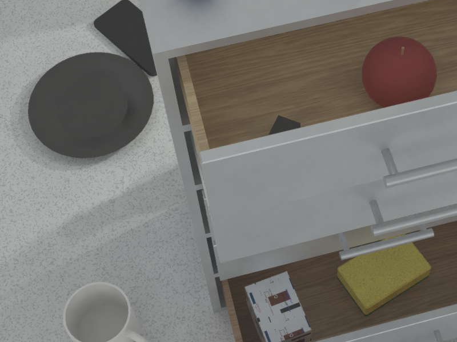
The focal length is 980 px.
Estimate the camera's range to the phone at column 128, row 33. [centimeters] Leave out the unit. 163
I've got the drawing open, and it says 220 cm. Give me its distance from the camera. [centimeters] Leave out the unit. 220
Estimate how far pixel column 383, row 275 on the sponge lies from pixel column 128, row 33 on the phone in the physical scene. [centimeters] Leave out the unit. 81
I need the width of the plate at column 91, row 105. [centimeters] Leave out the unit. 27
